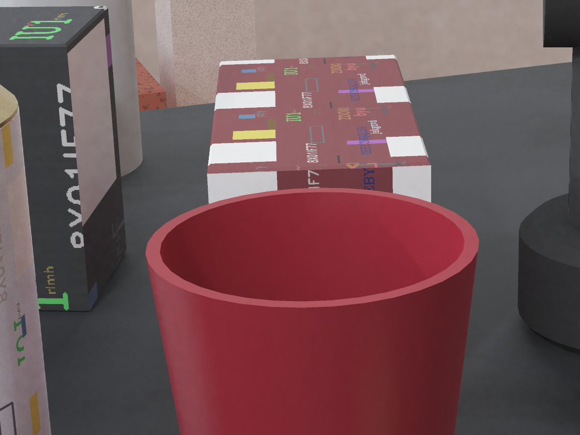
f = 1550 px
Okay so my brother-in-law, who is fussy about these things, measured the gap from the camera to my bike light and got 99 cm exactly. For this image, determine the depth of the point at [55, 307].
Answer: 53.1 cm.
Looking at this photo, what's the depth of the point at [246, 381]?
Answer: 30.3 cm.
